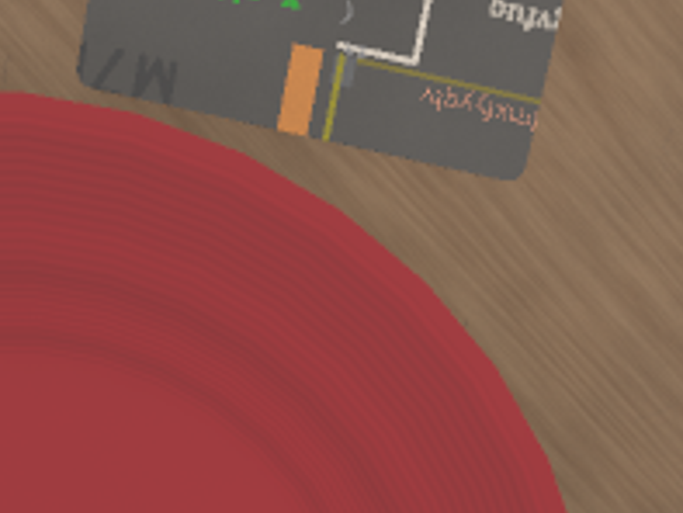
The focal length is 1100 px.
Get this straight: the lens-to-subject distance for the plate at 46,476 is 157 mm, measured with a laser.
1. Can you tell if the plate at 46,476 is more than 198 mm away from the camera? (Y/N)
N
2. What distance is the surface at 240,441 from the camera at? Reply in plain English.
155 mm.
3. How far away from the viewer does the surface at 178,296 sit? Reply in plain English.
The depth is 150 mm.
